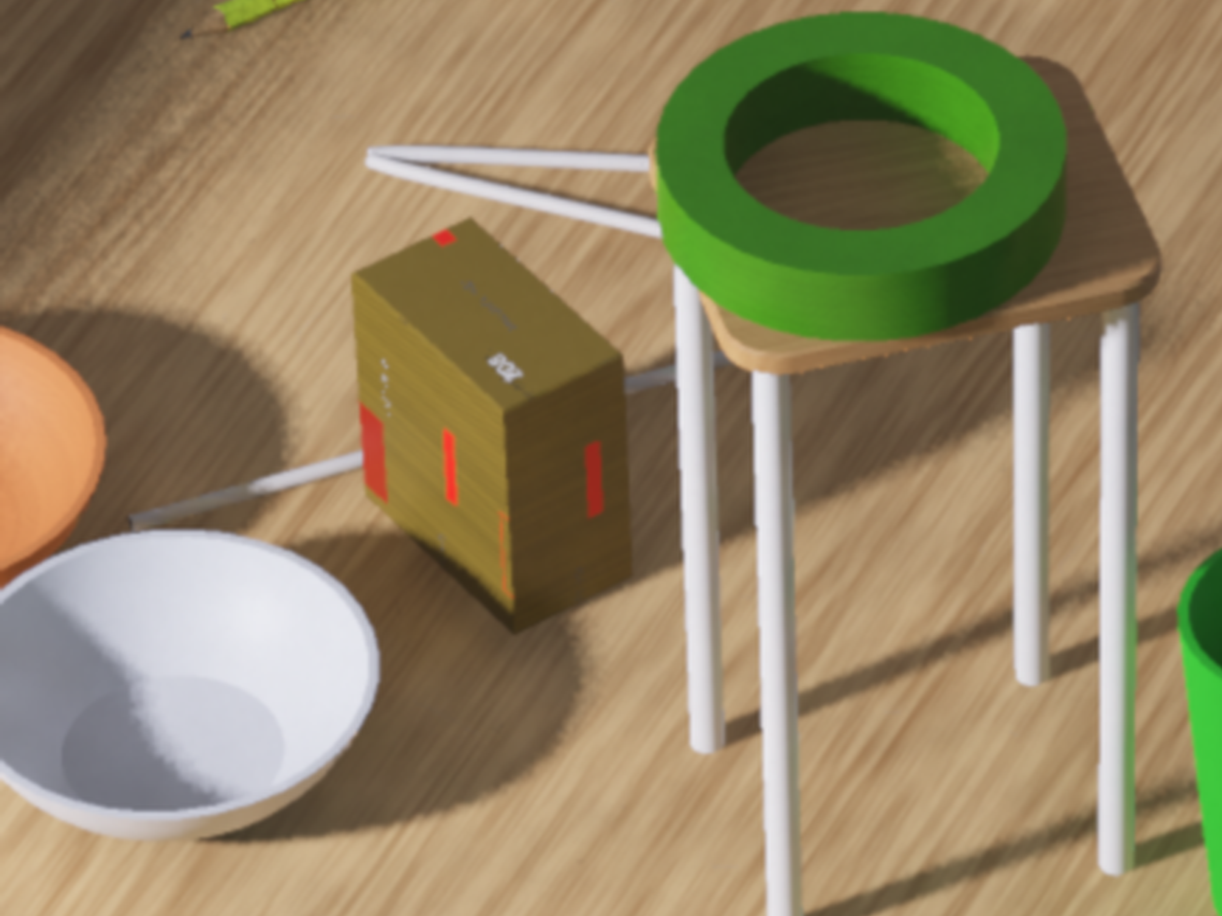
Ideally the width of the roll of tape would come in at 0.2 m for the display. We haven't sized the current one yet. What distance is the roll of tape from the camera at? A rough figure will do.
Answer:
2.6 m from the camera.
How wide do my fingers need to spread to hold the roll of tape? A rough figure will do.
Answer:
Maybe 0.1 m.
